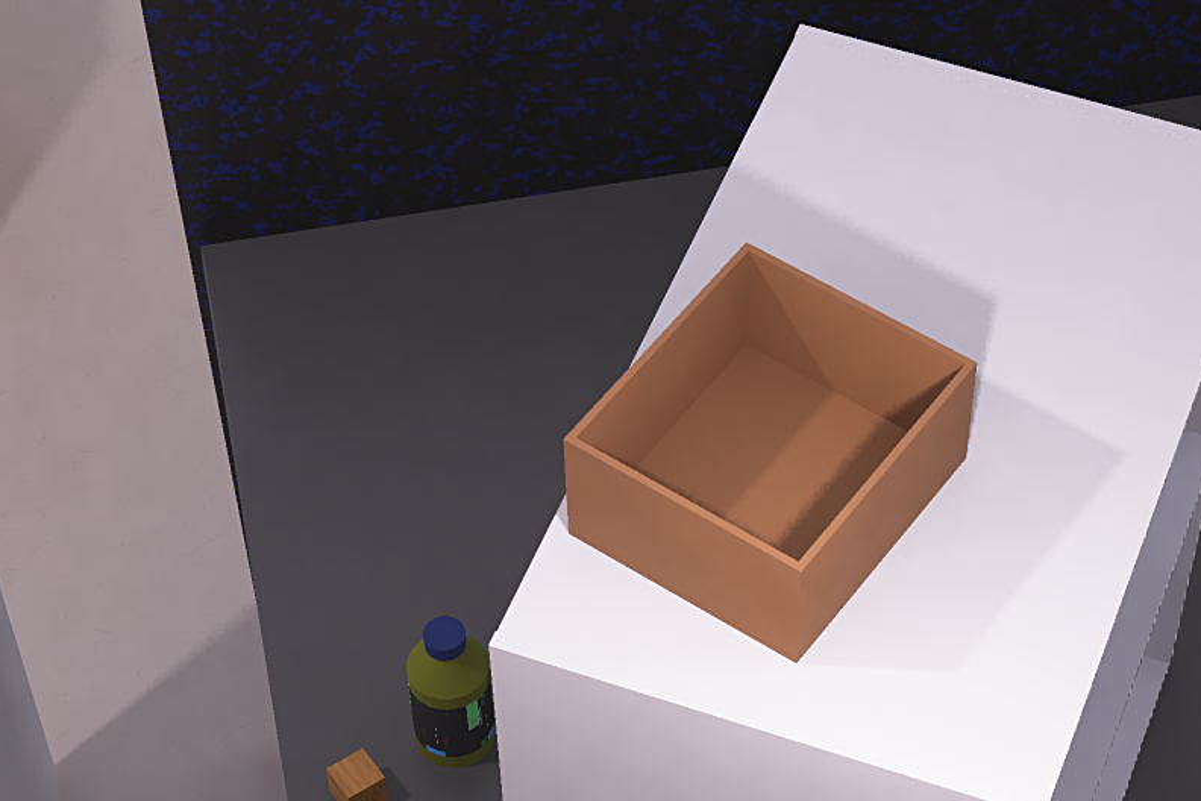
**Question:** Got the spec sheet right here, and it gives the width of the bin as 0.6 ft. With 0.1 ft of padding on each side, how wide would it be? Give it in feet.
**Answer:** 0.8 ft

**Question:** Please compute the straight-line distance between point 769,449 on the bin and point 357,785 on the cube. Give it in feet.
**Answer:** 2.1 ft

